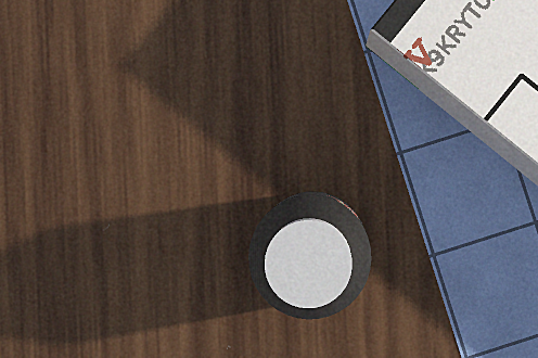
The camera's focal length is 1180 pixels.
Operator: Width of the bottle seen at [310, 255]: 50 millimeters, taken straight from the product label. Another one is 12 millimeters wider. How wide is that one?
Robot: 62 millimeters
